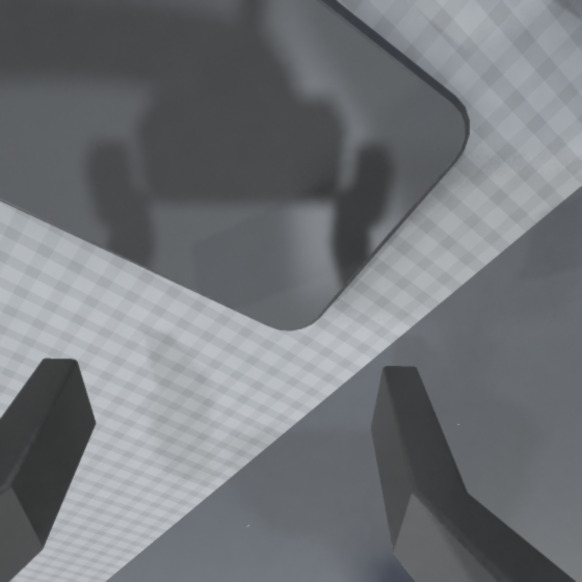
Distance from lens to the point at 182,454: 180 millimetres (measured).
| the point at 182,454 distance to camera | 180 millimetres |
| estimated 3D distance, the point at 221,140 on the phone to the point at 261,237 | 25 millimetres |
